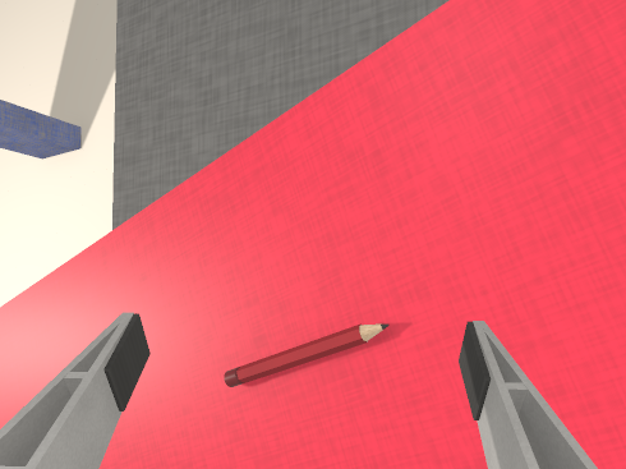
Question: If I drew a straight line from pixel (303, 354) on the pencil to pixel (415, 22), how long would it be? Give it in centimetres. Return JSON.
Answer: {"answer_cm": 17.1}

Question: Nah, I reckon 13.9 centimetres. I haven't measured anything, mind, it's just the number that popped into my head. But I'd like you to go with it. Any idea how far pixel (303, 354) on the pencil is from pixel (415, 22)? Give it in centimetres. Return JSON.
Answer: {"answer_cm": 17.1}

